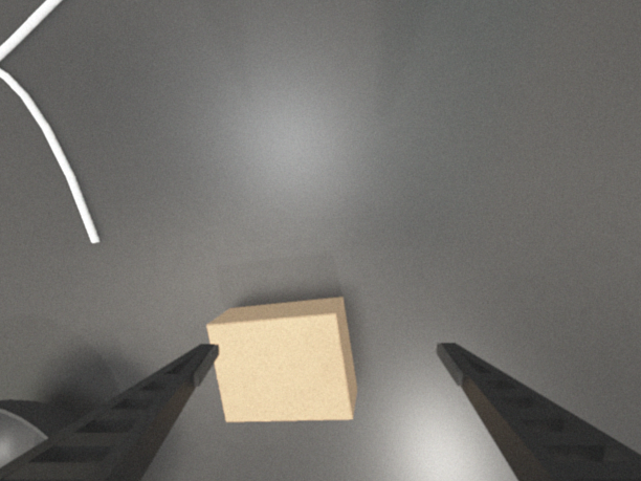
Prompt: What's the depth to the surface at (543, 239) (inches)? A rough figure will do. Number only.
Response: 7

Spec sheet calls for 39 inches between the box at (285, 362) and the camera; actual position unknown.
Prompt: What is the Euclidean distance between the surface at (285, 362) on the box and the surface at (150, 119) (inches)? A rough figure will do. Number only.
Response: 8

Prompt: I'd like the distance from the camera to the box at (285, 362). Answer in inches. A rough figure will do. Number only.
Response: 8

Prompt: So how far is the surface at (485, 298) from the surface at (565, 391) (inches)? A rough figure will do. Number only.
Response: 3

